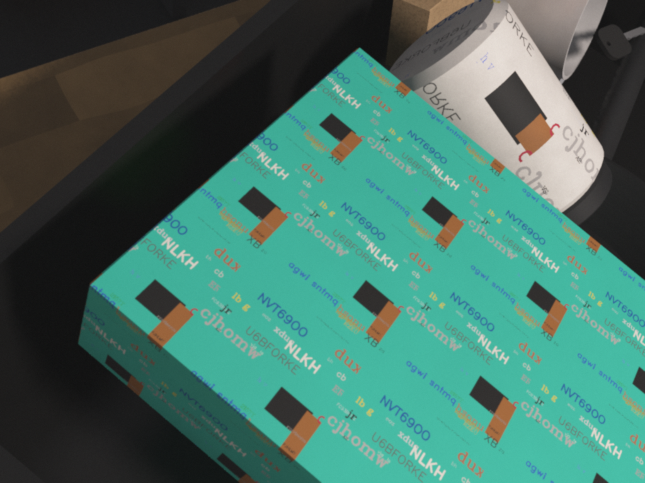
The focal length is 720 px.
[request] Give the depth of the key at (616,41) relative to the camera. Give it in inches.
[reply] 21.9 in, roughly.
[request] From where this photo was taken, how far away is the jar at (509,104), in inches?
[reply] It's about 15.9 in away.
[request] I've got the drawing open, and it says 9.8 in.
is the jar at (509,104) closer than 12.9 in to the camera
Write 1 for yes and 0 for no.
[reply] 1
